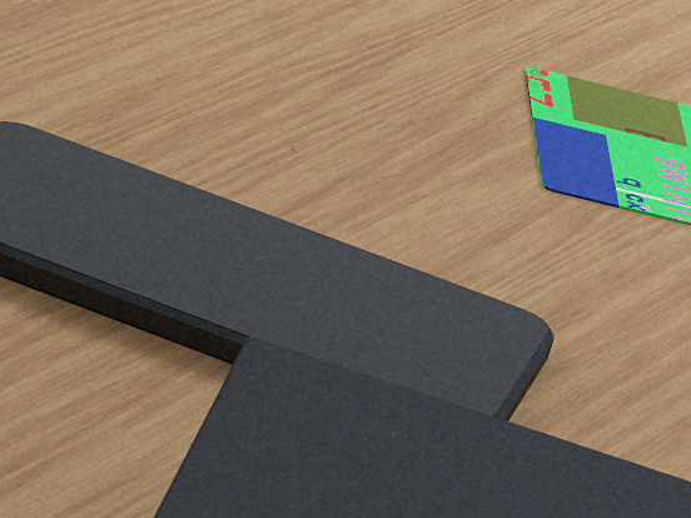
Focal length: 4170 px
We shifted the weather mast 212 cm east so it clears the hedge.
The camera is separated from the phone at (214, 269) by 100 cm.
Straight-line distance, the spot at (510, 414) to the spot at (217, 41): 21 cm.
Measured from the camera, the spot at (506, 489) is 81 cm away.
